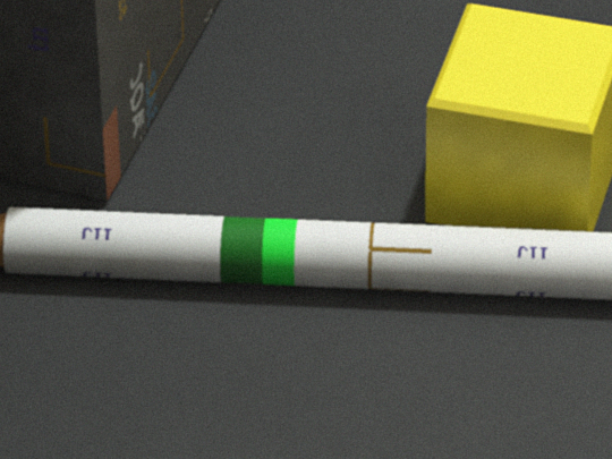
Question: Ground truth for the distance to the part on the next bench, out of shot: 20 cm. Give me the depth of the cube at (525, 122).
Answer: 47.7 cm

